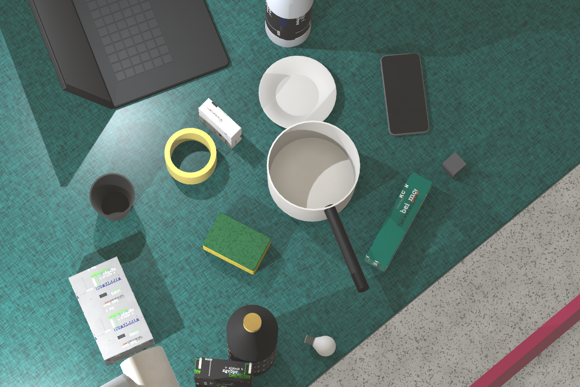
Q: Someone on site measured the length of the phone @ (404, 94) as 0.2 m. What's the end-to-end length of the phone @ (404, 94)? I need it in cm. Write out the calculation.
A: Physical size: about 20.0 cm (from the question)
So the length is 20.0 cm.
